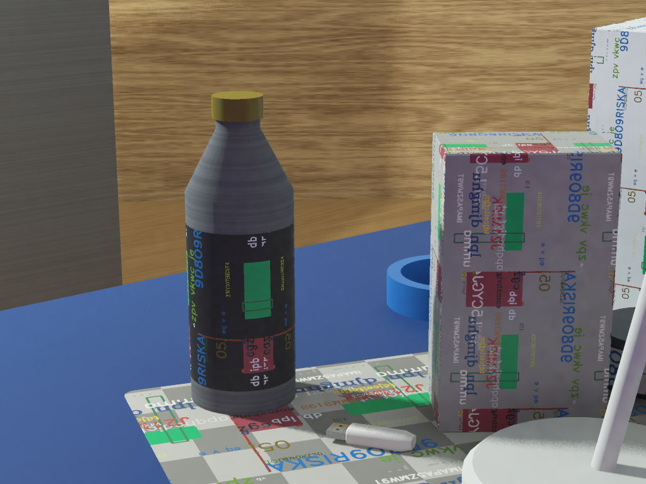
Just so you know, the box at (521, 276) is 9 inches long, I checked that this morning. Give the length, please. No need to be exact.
9 inches
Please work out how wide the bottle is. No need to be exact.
3 inches
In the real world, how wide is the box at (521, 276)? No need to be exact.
6 inches
